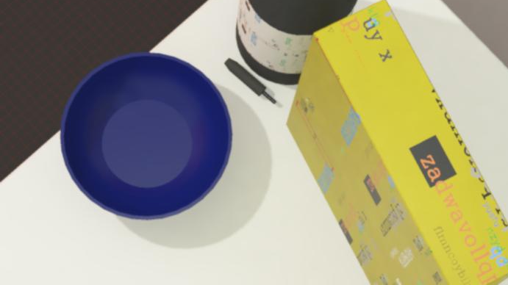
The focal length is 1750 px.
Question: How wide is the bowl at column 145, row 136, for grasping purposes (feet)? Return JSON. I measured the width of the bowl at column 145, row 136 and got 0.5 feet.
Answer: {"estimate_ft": 0.5}

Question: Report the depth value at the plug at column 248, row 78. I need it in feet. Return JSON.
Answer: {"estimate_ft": 5.3}

